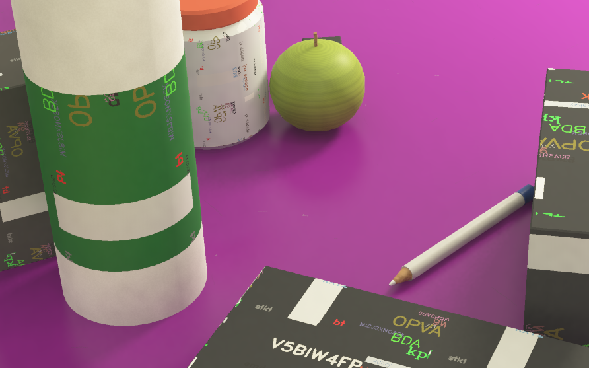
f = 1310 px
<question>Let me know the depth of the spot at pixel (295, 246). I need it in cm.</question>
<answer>81.8 centimetres</answer>
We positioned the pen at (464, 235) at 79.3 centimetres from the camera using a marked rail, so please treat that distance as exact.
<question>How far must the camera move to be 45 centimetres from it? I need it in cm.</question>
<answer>34.3 centimetres</answer>
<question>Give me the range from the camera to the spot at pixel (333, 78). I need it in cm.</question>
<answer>87.7 centimetres</answer>
